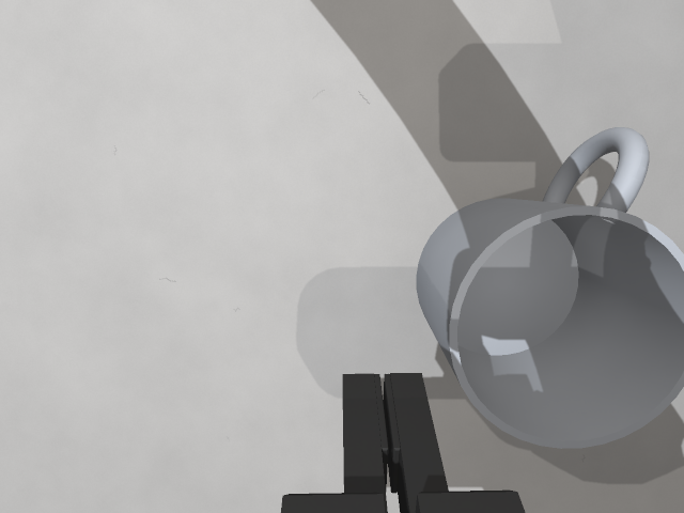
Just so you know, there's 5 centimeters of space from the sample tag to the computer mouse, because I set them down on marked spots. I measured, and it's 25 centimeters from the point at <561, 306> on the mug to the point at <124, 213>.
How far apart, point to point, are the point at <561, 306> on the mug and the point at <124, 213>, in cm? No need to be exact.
Measured point to point, the point at <561, 306> on the mug and the point at <124, 213> are 25 centimeters apart.

